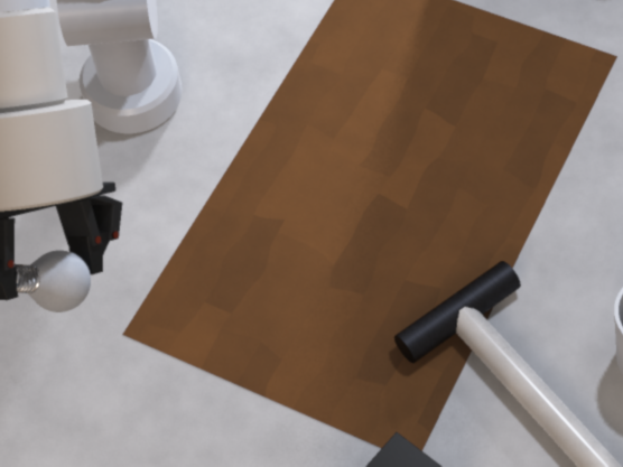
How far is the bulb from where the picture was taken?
88.2cm.
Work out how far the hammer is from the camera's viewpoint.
116.7cm.
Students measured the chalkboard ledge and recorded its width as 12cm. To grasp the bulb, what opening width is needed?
3.8cm.
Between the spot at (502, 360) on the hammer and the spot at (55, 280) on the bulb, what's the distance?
41.5cm.
